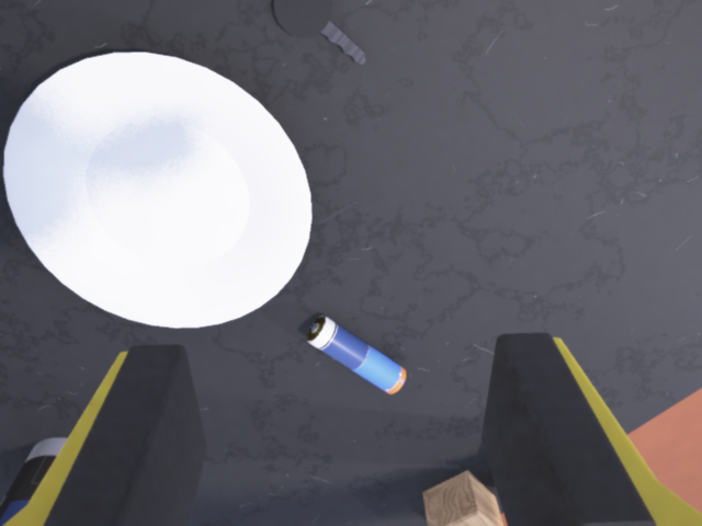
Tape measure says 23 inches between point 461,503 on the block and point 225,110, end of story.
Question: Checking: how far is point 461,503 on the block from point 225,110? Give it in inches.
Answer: 23 inches

